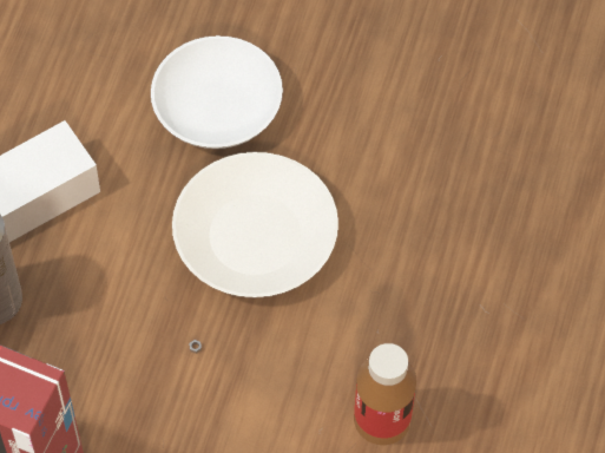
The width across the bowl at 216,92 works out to 0.12 m.
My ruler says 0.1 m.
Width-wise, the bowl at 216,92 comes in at 0.1 m.
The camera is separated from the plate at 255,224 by 1.5 m.
